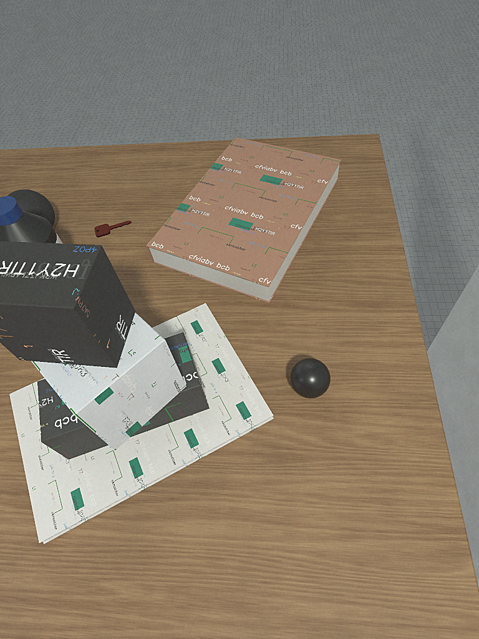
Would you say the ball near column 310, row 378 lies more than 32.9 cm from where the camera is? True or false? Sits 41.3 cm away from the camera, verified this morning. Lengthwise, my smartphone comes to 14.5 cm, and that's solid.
True.
